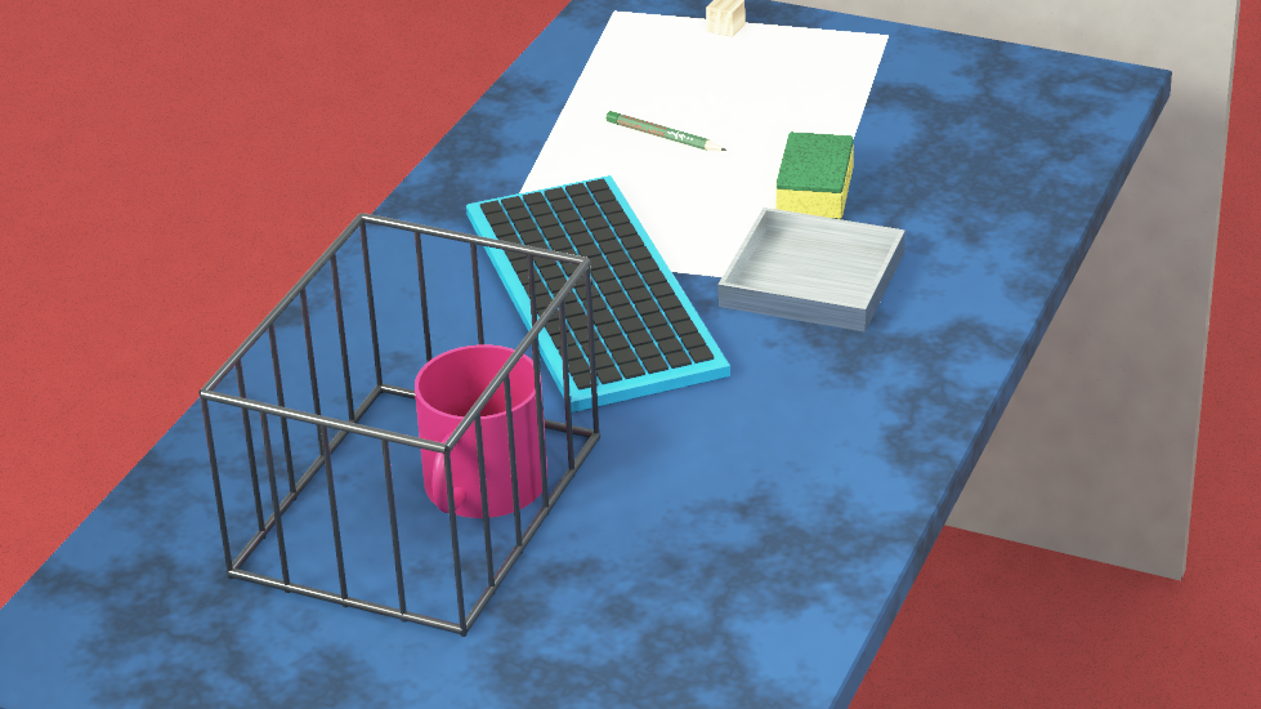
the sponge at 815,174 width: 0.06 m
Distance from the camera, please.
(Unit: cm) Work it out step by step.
Actual span = 6.0 cm (given)
Edge pixels: (781, 167), (849, 178)
Span in the image = sqrt((849 - 781)^2 + (178 - 167)^2) = 69 px
Focal length ≈ 2720 px
Depth = focal length * actual span / span in the image = 2720 * 6.0 / 69 = 236.5 cm
